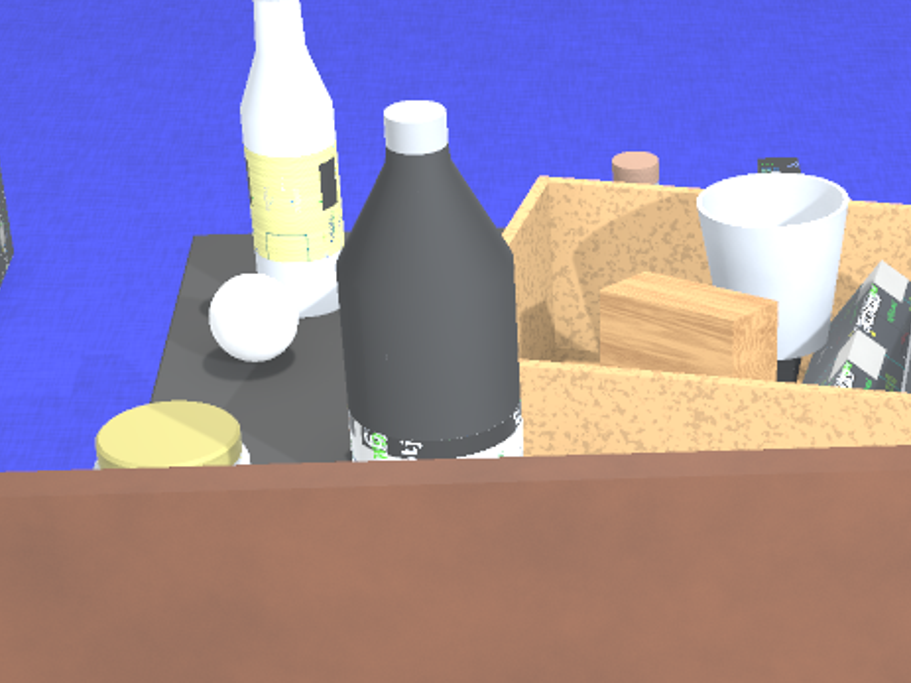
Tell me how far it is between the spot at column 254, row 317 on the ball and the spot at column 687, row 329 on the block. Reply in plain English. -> About 0.32 m apart.
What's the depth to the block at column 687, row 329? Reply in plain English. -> About 1.56 m from the camera.
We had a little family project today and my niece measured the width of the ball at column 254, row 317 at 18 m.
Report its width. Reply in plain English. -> About 0.06 m, going by the photo. Is 18 m a typo?
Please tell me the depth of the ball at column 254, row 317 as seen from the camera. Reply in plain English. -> 1.71 m from the camera.
